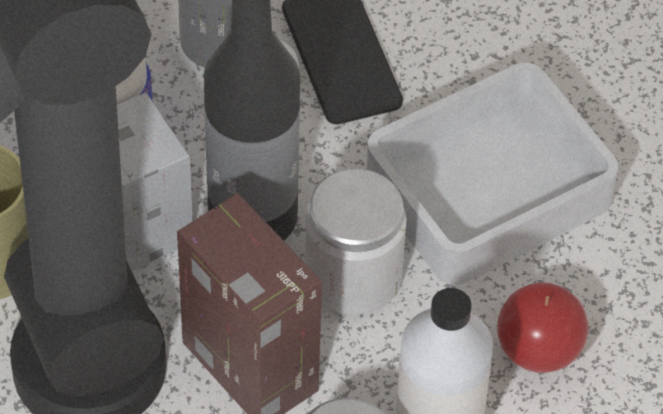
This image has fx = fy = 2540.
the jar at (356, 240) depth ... 2 m
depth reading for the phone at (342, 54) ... 2.24 m
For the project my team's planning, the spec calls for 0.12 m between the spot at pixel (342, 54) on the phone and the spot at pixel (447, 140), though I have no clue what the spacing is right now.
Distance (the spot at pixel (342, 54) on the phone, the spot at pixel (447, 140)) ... 0.13 m
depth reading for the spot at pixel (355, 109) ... 2.2 m
